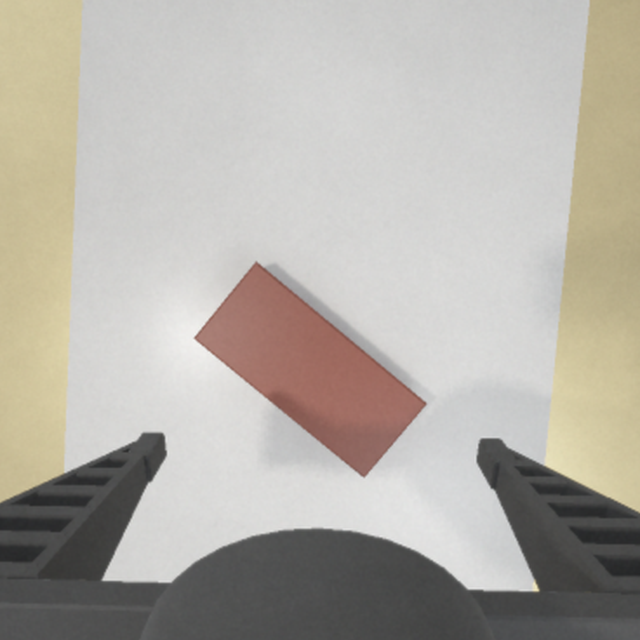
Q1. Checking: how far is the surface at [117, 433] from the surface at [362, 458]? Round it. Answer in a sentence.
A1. That's roughly 14 cm.

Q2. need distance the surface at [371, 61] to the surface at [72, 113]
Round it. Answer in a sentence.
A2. It comes to 17 cm.

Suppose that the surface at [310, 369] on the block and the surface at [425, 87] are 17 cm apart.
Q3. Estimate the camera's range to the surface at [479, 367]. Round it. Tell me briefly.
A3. 26 cm.

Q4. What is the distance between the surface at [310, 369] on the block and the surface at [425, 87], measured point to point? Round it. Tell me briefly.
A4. Straight line: 17 cm.

